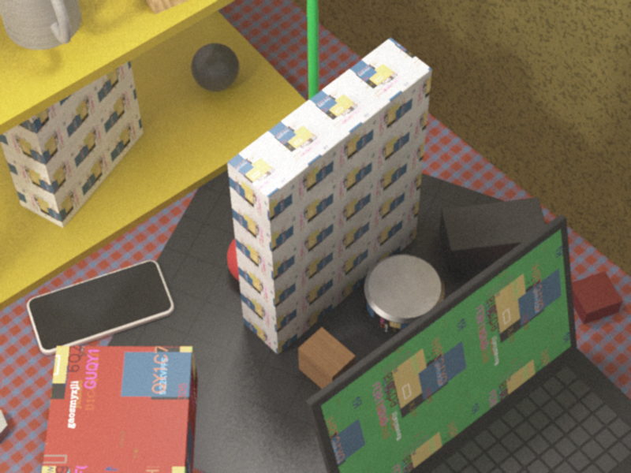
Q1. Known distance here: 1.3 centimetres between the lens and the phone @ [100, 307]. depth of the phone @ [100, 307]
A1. I think there's been a mix-up: it looks like 152 centimetres, not 1.3 centimetres.

